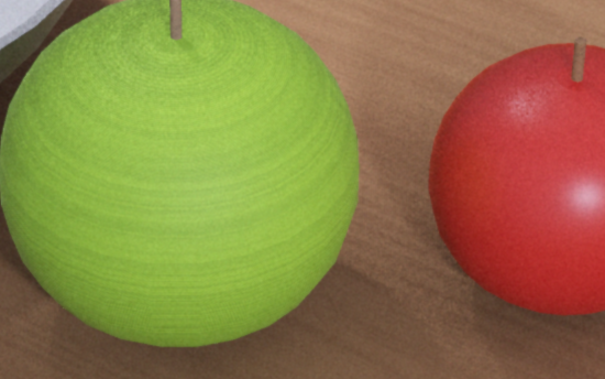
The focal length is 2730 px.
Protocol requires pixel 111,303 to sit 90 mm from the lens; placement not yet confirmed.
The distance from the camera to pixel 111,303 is 572 mm.
